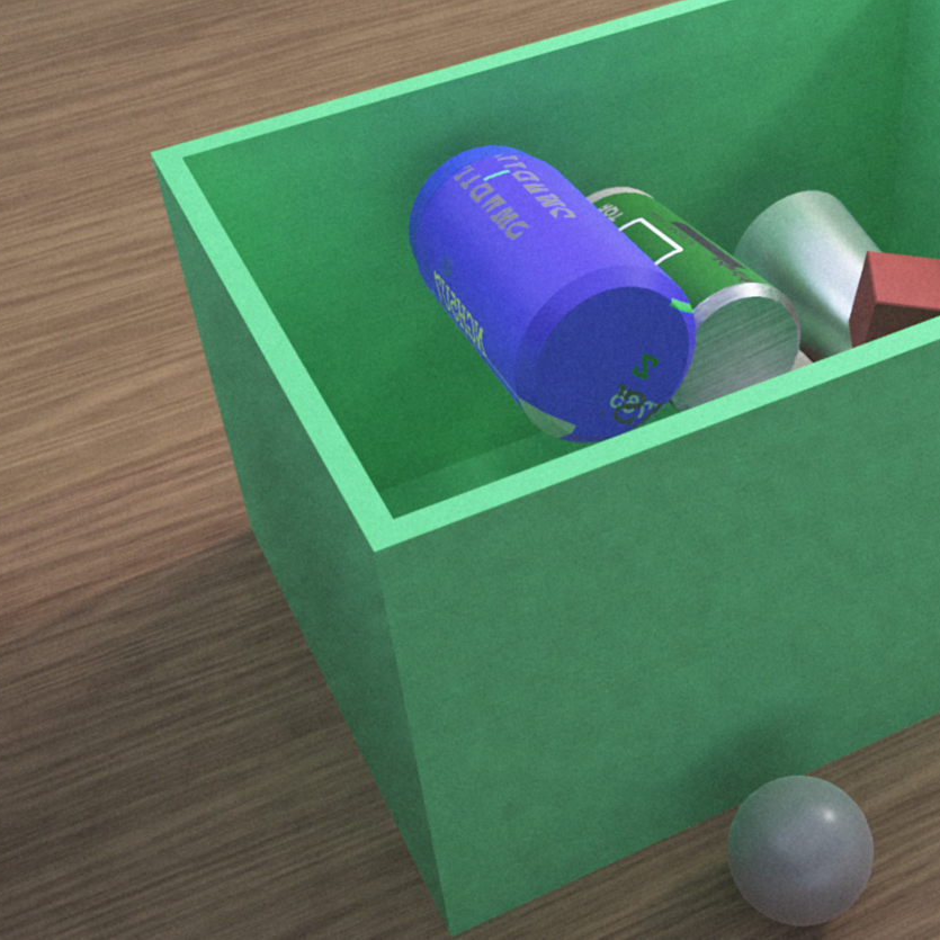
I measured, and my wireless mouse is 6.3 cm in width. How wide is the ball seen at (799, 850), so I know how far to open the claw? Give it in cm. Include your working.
Depth ≈ 64.2 cm
Endpoints: (727, 850), (873, 850)
Size in pixels = 873 - 727 = 146 px
Focal length ≈ 1680 px
Actual size = depth · size in pixels / focal length = 64.2 · 146 / 1680 = 5.6 cm
